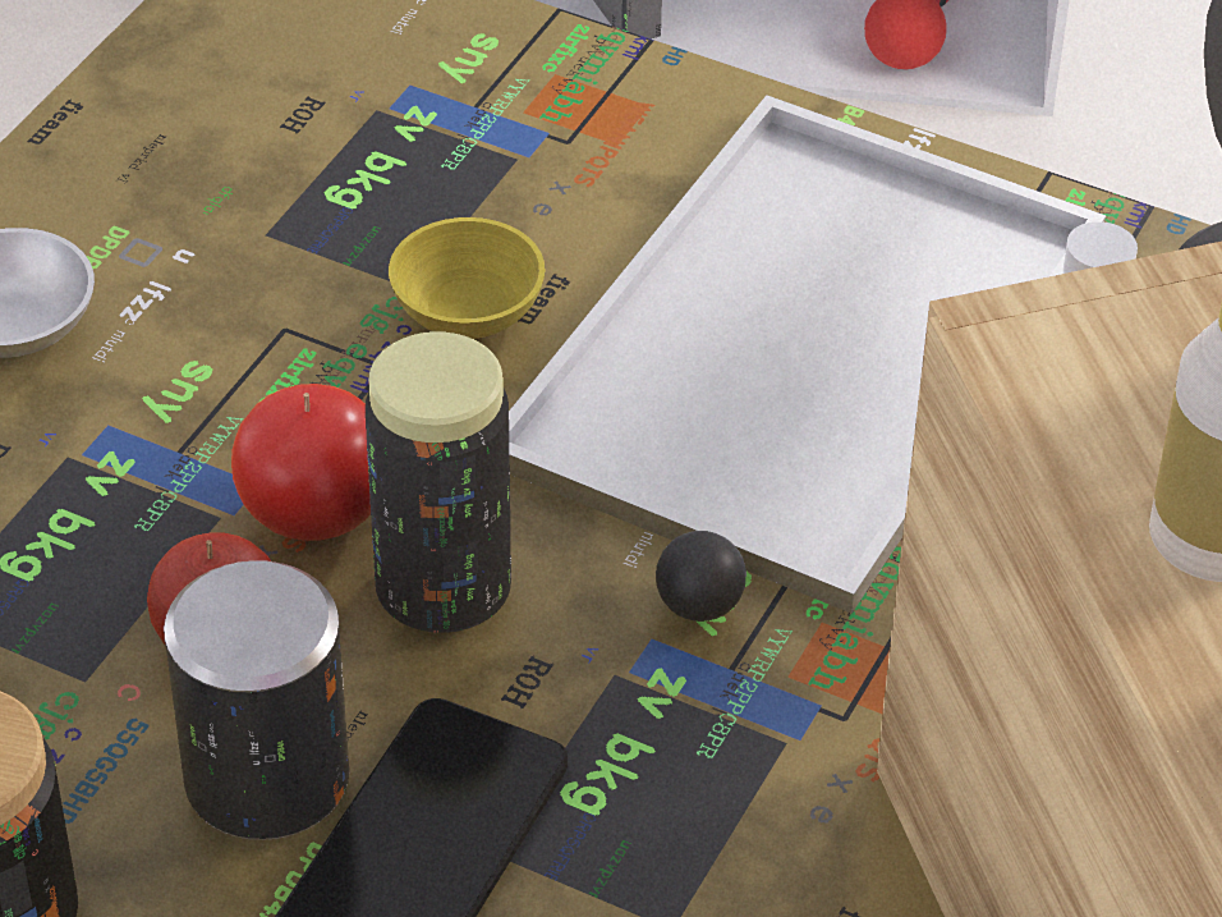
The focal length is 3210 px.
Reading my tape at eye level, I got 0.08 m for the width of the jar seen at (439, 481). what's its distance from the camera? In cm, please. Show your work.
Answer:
Real size = 8.0 cm (given)
Edges: (369, 484), (508, 480)
Apparent size = sqrt((508 - 369)^2 + (484 - 480)^2) = 139 px
Distance from the camera = focal length * real size / apparent size = 3210 * 8.0 / 139 = 184.7 cm
